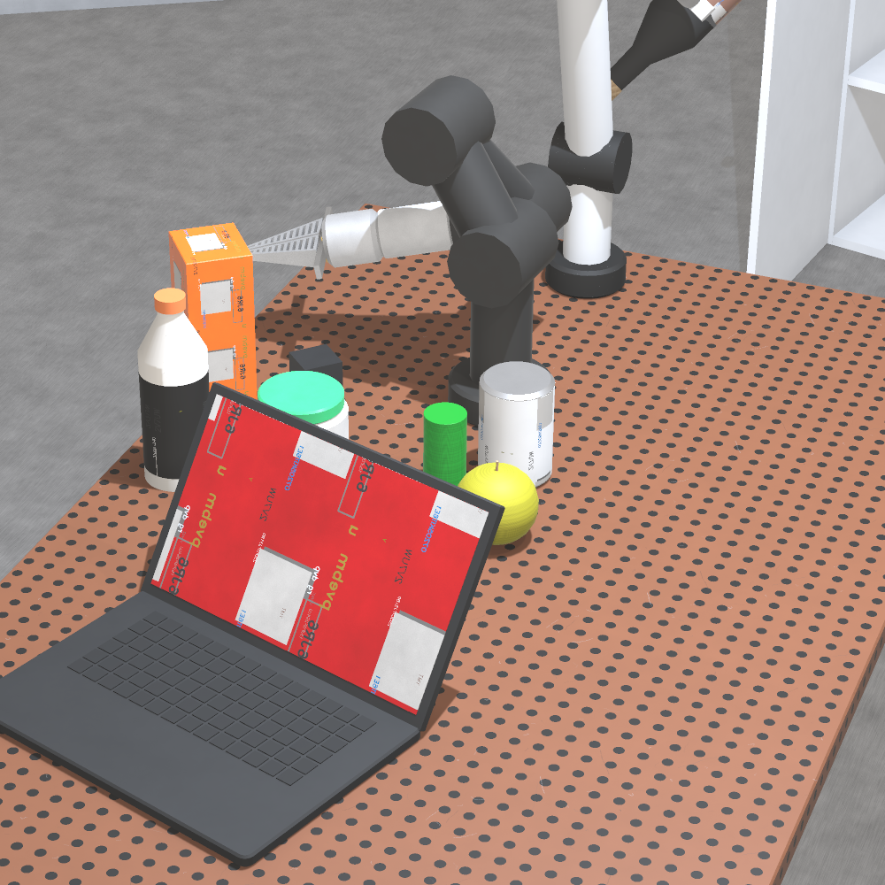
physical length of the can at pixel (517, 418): 0.3 ft.
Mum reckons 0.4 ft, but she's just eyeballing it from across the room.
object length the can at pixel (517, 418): 0.3 ft.
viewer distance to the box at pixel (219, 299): 8.6 ft.
